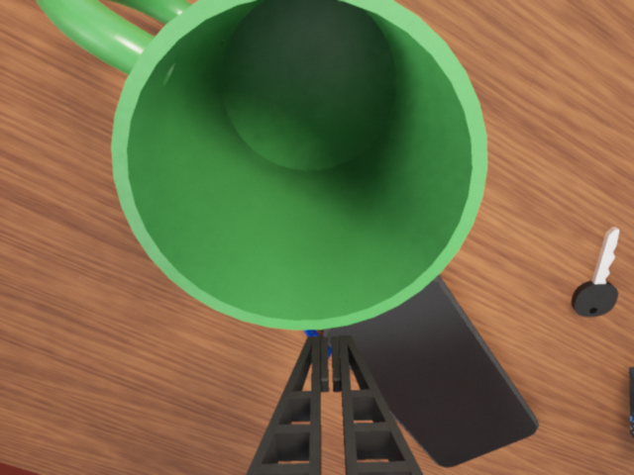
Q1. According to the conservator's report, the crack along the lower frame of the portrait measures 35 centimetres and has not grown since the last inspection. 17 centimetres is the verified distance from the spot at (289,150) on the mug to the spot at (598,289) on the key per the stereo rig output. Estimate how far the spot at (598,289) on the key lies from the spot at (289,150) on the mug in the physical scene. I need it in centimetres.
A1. 17 centimetres

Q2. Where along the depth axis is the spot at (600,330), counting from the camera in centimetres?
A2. 25 centimetres

